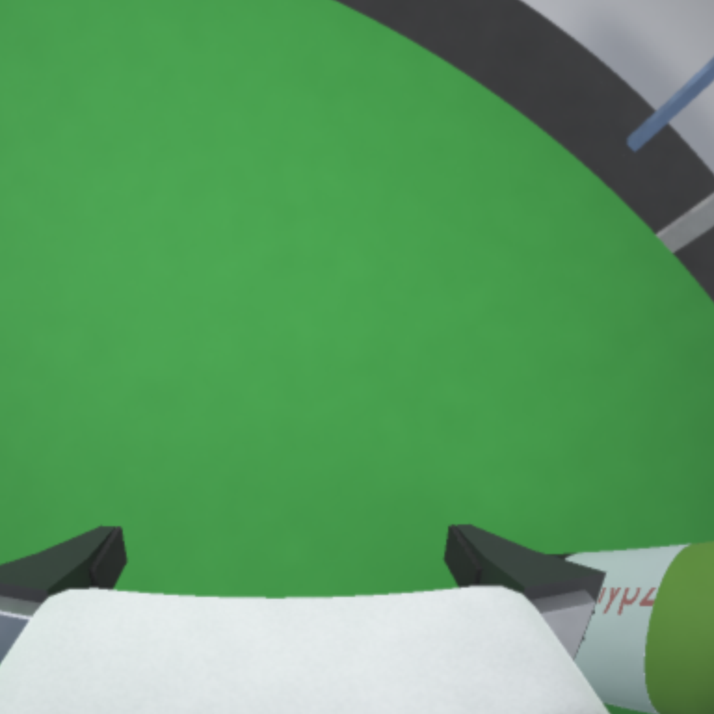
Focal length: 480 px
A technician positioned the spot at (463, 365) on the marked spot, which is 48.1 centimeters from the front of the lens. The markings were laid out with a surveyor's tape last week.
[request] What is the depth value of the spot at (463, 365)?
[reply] 48.1 centimeters.
